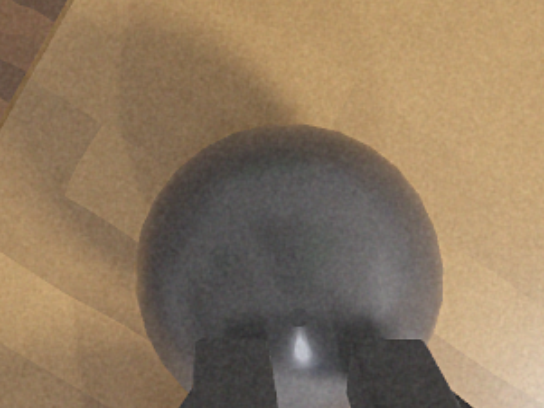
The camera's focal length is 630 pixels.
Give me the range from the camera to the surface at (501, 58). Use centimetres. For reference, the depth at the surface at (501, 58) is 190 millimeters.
19 cm.
